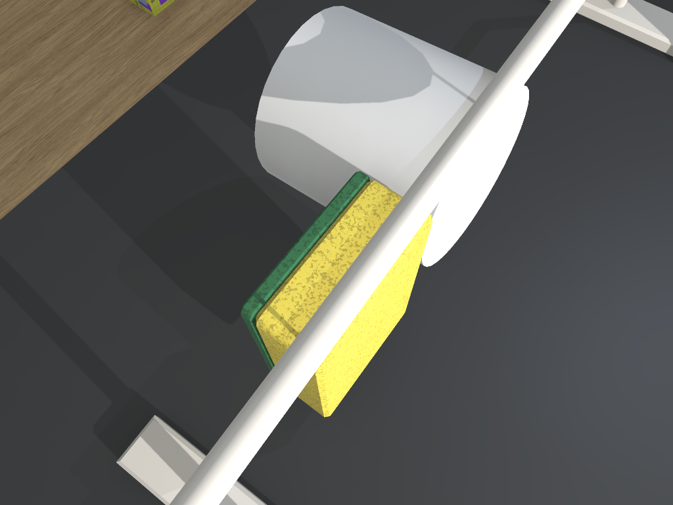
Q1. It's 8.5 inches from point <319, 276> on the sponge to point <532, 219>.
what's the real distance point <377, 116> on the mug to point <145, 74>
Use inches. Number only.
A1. 56.4

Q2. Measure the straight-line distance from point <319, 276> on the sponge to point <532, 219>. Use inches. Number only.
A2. 8.5

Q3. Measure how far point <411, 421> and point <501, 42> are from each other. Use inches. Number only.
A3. 11.4

